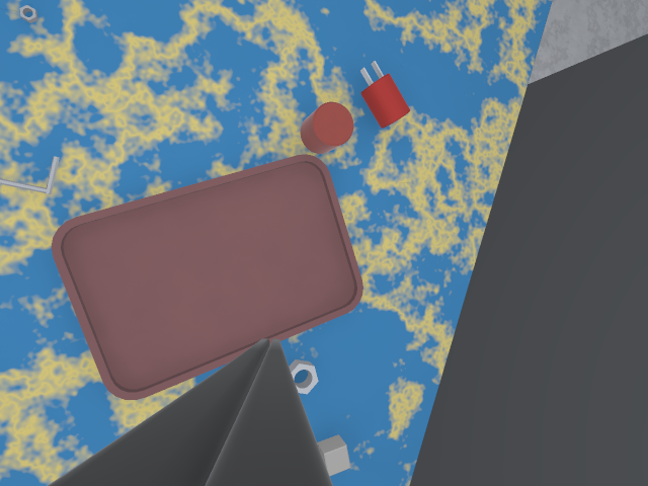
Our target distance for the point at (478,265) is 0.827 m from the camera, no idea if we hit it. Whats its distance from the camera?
0.836 m
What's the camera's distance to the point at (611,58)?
0.702 m
